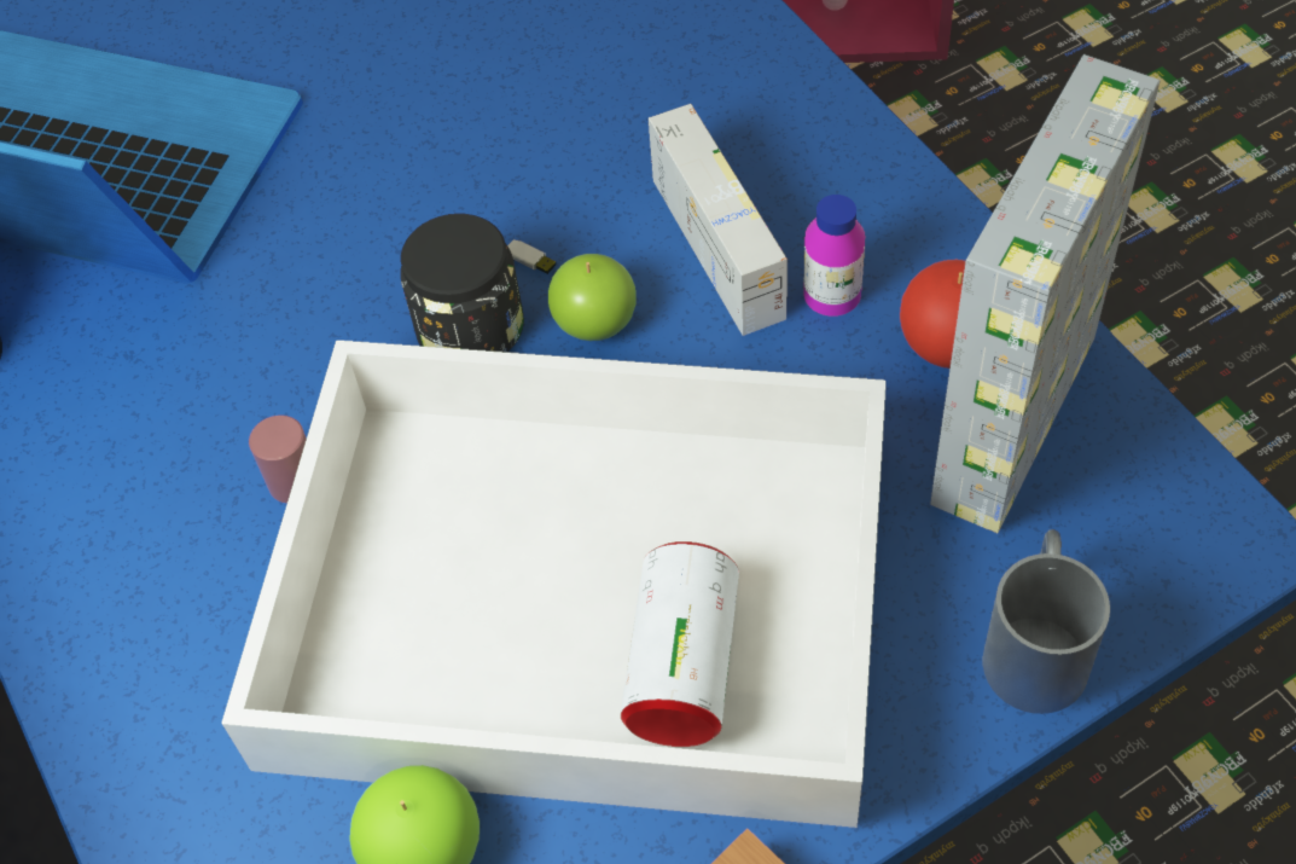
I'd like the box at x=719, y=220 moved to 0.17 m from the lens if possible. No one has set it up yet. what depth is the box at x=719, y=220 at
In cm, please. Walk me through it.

Actual size ≈ 19.5 cm
Endpoints: (659, 115), (779, 322)
Apparent size = √((779 − 659)² + (322 − 115)²) = 239 px
Focal length ≈ 1700 px
Depth = focal length × actual size / apparent size = 1700 × 19.5 / 239 = 138.7 cm
